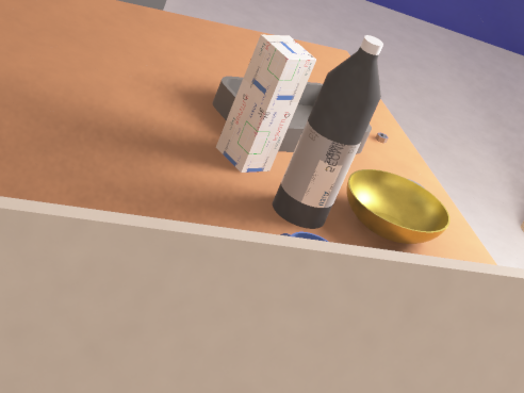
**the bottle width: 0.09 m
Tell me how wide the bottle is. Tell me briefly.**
No need to estimate: it's 0.09 m.

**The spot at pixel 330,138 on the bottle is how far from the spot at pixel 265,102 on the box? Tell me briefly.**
I get 0.16 m.

